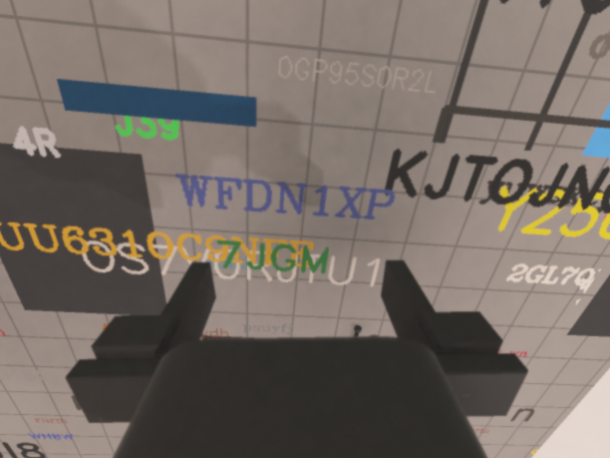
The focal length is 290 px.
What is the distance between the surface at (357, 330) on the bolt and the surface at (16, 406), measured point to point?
0.272 m
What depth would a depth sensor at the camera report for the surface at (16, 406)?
0.225 m
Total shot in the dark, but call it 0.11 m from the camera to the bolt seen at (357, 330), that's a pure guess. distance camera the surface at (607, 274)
0.182 m
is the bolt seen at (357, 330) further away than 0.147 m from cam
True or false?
true
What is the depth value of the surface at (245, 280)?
0.175 m
